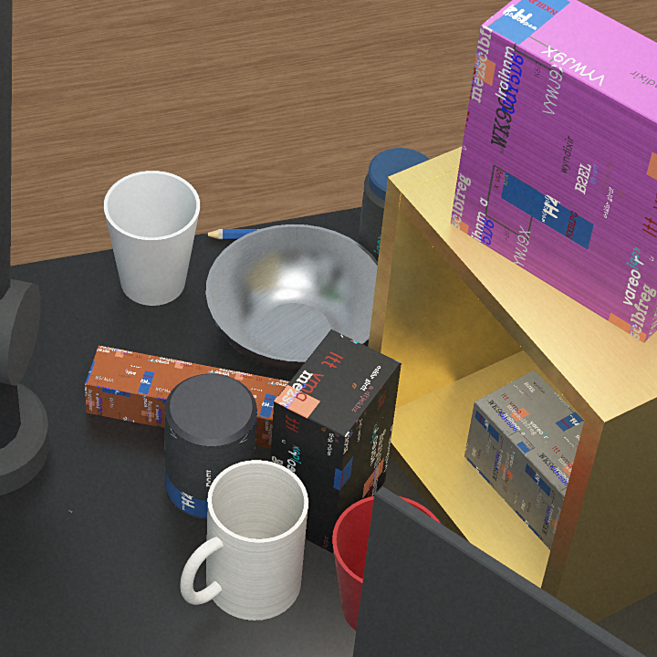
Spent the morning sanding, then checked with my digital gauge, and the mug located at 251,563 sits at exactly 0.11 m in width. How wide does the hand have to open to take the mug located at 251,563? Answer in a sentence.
In reality, the mug located at 251,563 is 0.11 m wide.
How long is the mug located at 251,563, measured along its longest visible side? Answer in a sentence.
The longest visible dimension of the mug located at 251,563 is 0.18 m.
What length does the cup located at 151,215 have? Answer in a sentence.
The true length of the cup located at 151,215, not its pixel size, is 0.16 m.
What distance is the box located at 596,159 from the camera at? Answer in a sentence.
The camera sees the box located at 596,159 at a depth of 1.76 m.
